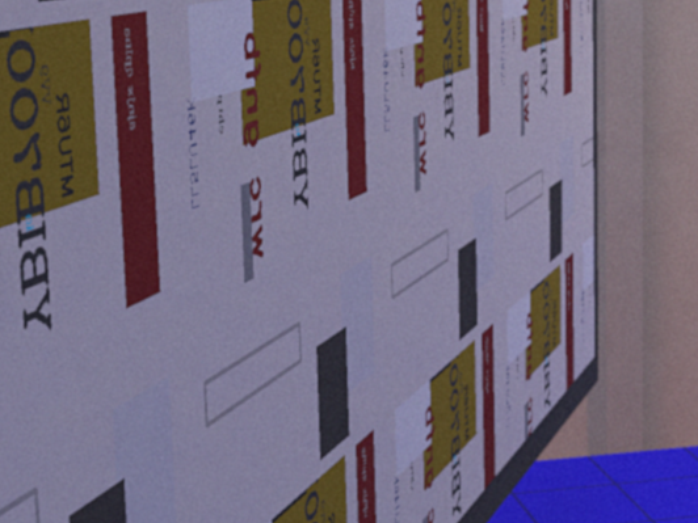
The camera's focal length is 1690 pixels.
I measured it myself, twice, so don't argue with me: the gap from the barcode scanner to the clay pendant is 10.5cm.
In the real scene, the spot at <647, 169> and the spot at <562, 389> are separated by 224.9cm, point to point.
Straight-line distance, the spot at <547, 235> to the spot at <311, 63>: 20.3cm.
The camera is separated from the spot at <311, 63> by 32.7cm.
